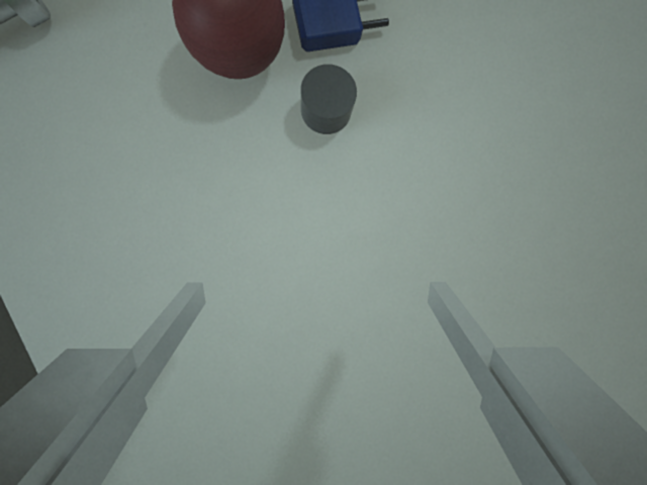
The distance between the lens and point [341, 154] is 19.7 cm.
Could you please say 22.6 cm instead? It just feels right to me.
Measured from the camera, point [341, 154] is 19.7 cm away.
